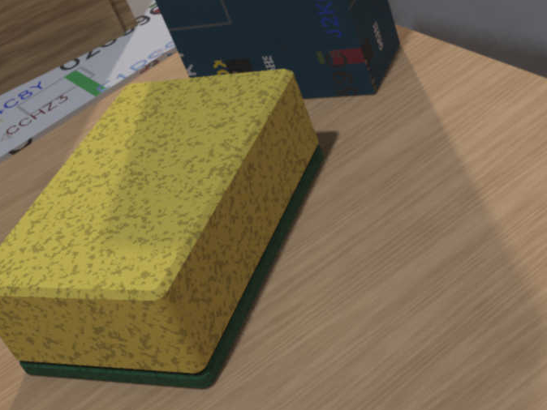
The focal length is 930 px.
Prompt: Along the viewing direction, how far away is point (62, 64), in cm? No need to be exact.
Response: approx. 50 cm

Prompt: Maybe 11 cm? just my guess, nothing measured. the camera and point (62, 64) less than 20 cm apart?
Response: no

